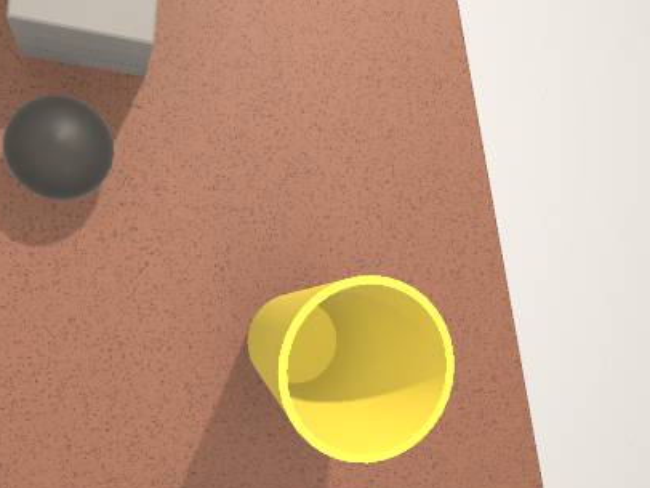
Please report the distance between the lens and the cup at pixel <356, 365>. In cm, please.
32.8 cm

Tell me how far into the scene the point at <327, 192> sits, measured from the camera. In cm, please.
35.9 cm

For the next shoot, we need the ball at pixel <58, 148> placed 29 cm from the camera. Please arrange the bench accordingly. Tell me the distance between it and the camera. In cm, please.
28.3 cm

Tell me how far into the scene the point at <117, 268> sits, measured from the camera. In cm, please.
32.9 cm

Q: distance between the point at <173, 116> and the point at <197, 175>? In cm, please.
2.9 cm

